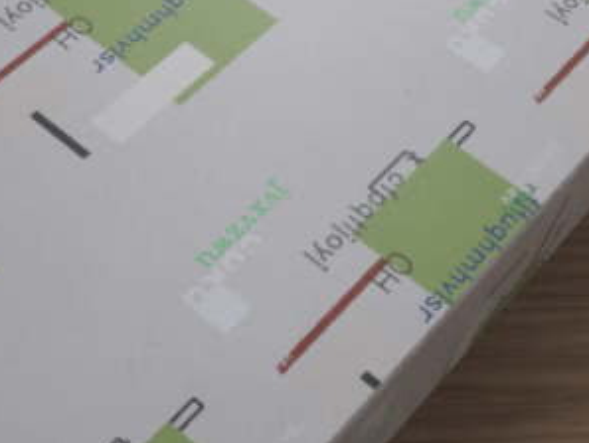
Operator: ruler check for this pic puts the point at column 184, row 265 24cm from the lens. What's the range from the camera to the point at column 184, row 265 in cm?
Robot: 24cm.
